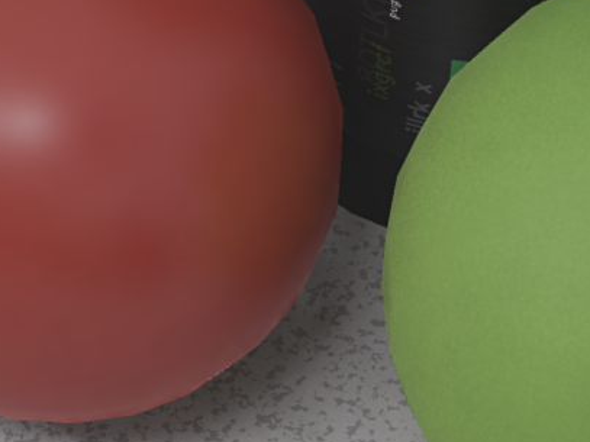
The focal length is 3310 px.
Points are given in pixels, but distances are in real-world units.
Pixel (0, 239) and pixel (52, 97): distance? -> 2 cm
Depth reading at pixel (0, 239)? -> 39 cm
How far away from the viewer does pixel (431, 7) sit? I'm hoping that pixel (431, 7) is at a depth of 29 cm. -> 43 cm
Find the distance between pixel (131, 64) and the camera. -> 40 cm
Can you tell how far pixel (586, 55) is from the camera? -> 39 cm
